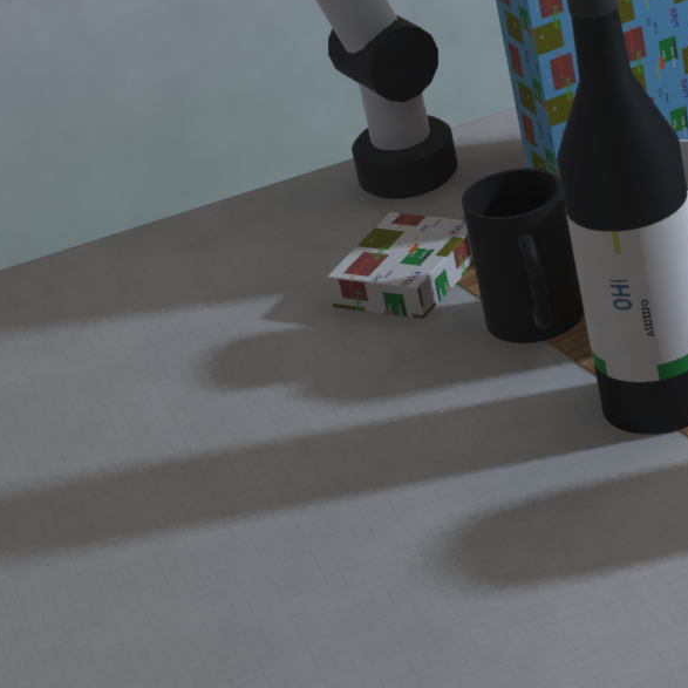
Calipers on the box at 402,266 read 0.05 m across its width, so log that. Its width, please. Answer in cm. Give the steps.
Actual size ≈ 5.0 cm (as stated)
No estimate is needed, so the answer is 5.0 cm.
